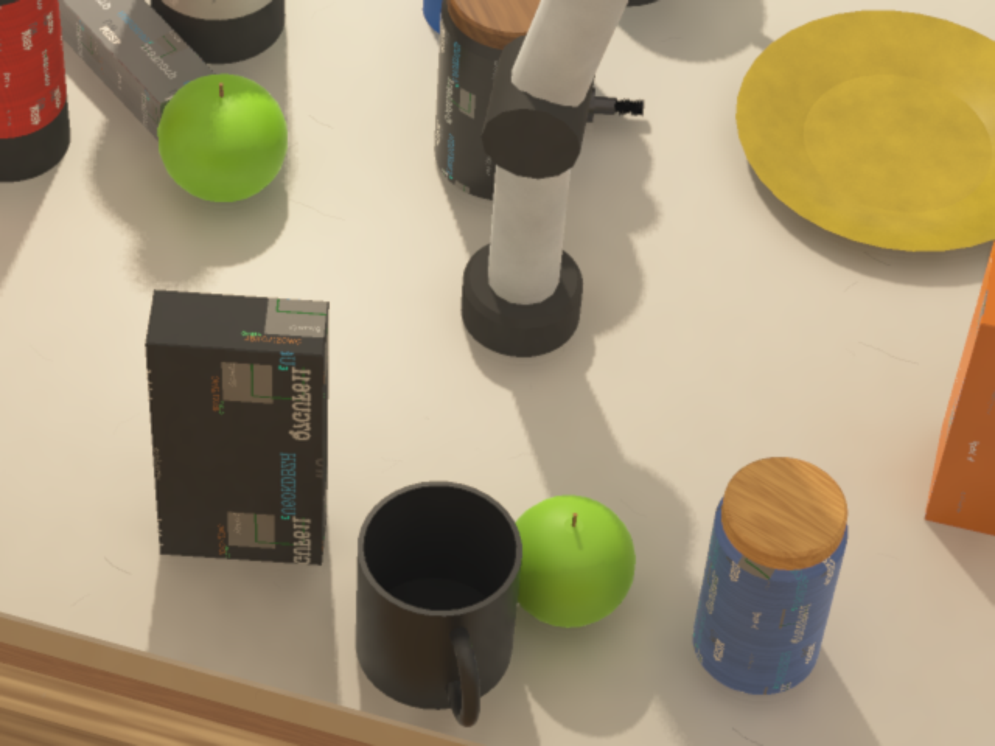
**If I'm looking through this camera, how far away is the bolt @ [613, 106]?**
1.81 m

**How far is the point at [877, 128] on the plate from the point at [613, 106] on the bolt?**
0.17 m

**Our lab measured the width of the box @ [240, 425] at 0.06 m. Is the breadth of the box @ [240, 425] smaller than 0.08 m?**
Yes

